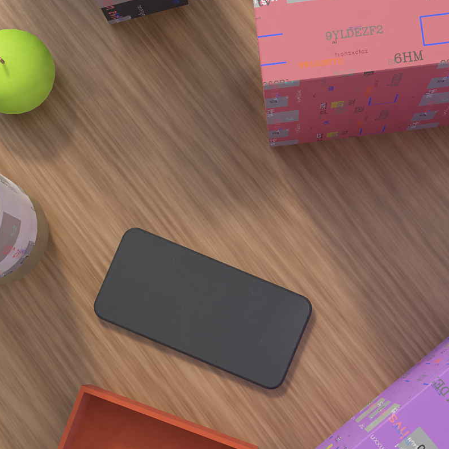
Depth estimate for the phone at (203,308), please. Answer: Somewhere near 86.9 cm.
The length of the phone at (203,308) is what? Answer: Maybe 14.8 cm.
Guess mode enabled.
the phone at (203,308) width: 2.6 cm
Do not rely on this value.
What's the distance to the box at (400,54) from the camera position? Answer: The depth is 68.8 cm.
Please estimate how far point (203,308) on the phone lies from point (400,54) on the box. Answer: Around 26.7 cm.
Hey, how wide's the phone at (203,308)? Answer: 7.2 cm wide.
